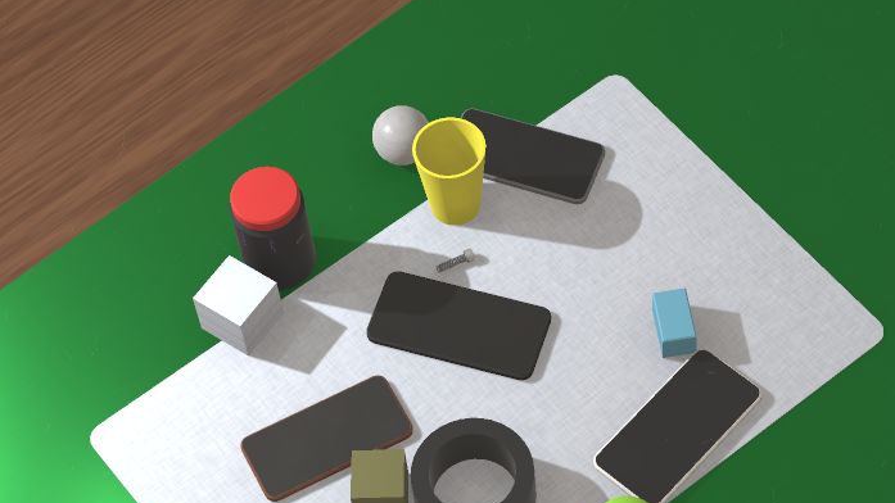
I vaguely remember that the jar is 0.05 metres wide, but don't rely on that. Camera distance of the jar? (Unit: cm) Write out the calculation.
True size ~ 6.6 cm
Opposite edges: (236, 237), (307, 219)
Size in the image = sqrt((307 - 236)**2 + (237 - 219)**2) = 73 px
Focal length ~ 2510 px
Distance from the camera = focal length * true size / size in the image = 2510 * 6.6 / 73 = 226.9 cm
